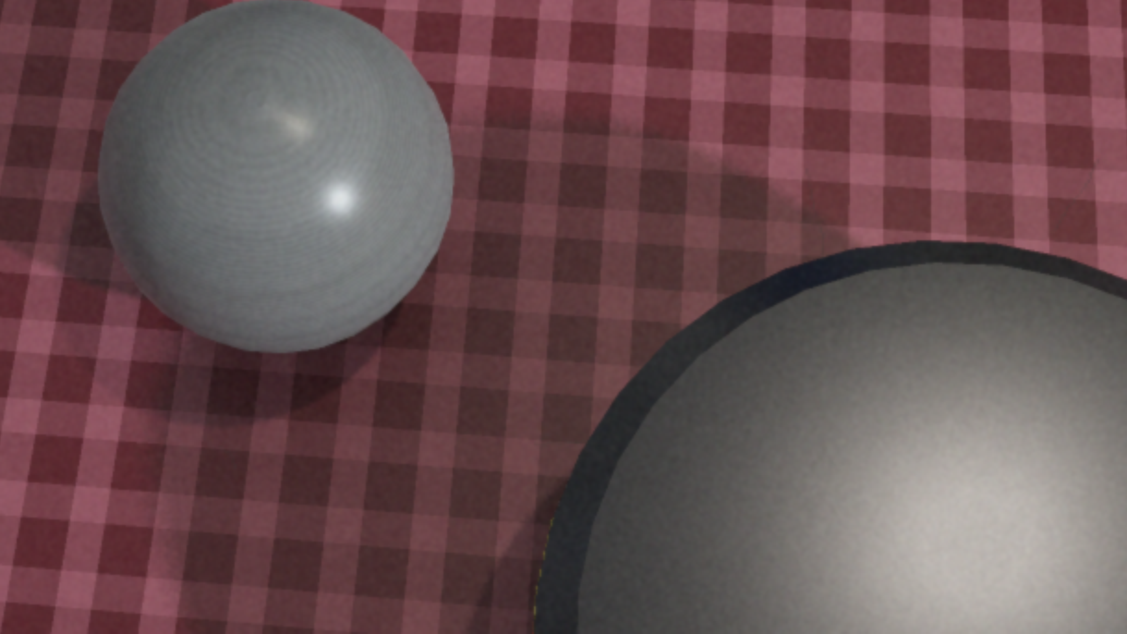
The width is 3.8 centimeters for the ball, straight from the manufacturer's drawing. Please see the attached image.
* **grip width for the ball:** 3.8 centimeters
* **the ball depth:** 19.7 centimeters
